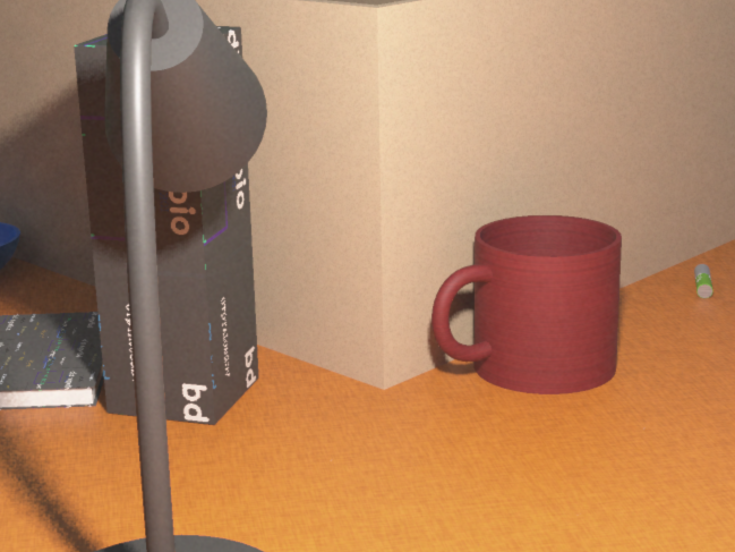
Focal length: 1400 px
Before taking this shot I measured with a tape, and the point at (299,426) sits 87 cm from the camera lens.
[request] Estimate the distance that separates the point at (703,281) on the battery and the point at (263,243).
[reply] approximately 34.8 cm
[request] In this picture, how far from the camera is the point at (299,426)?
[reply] 87 cm
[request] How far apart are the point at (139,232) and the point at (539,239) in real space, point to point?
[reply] approximately 44 cm
